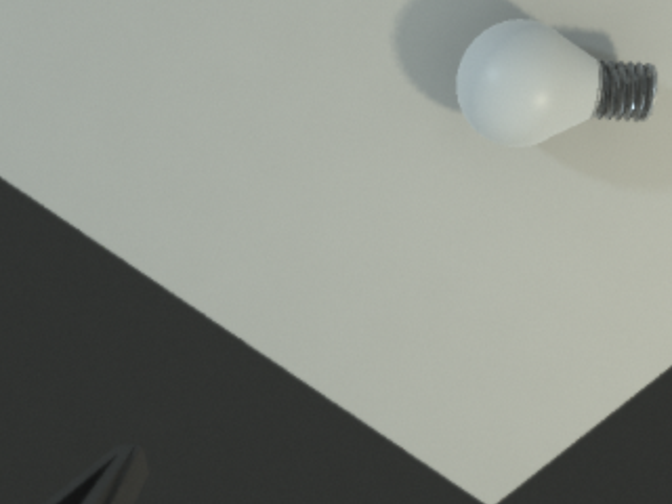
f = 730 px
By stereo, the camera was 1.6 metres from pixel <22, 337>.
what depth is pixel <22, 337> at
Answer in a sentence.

It's 1.6 metres away.

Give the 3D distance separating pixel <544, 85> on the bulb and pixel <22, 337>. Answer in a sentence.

It comes to 1.481 metres.

